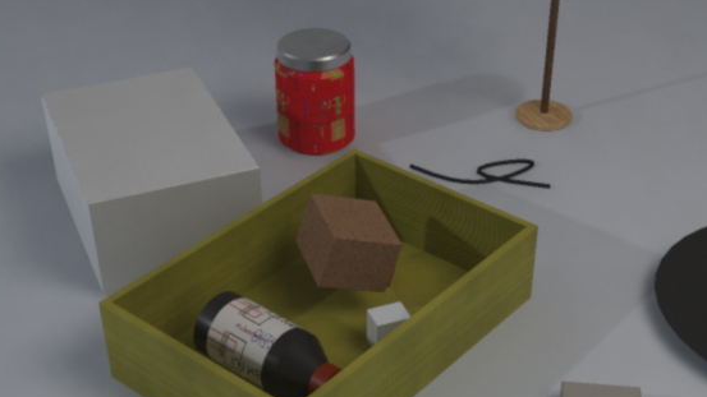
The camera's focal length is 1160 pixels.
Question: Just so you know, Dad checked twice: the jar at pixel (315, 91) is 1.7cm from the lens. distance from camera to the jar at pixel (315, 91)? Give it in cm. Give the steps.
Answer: 1.7cm can't be right, so I'll go by the picture.
Actual size ≈ 12.7 cm
Opposite edges: (313, 28), (317, 154)
Apparent size = √((317 - 313)² + (154 - 28)²) = 126 px
Distance = focal length · actual size / apparent size = 1160 · 12.7 / 126 = 116.9 cm
